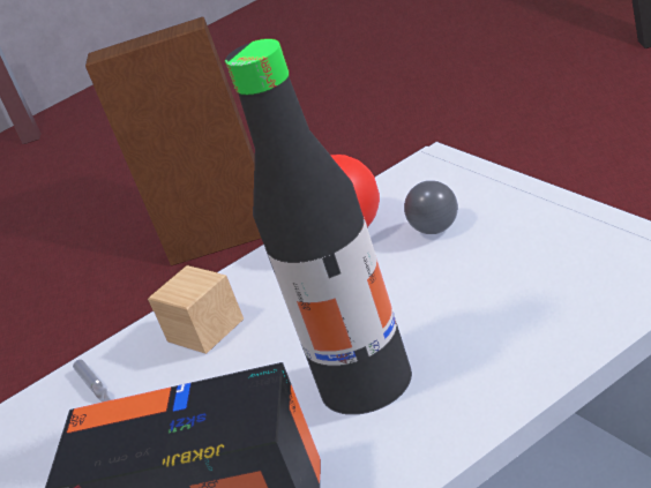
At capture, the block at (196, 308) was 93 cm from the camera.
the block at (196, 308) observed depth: 93 cm
